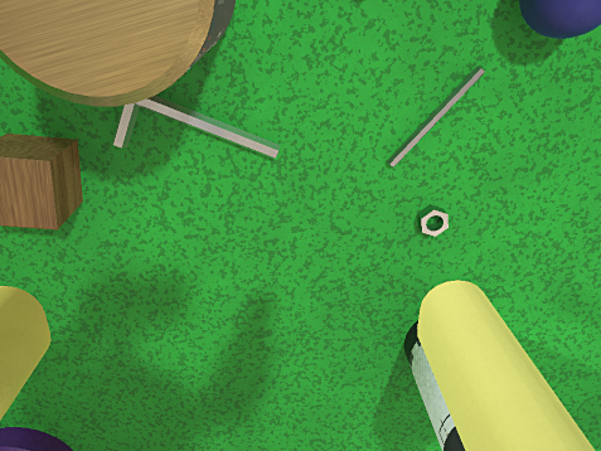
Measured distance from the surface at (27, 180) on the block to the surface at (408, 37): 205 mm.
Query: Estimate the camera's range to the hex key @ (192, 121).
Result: 242 mm.
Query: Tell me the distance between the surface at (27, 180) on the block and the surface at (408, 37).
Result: 205 mm.
